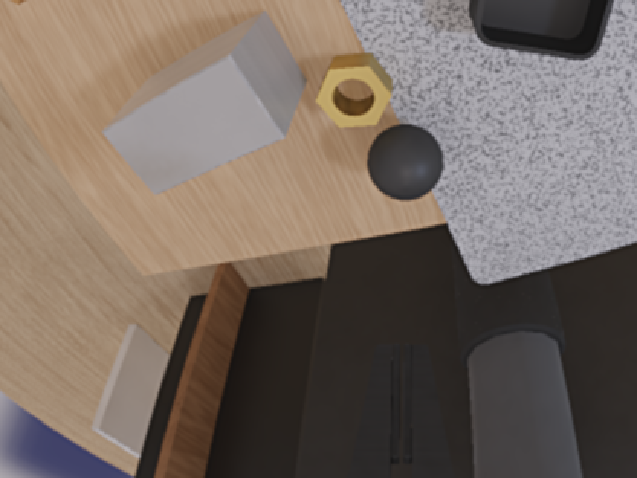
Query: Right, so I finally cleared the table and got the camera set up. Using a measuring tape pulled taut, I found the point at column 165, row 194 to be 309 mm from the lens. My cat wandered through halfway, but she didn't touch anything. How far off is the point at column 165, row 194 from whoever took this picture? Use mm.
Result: 309
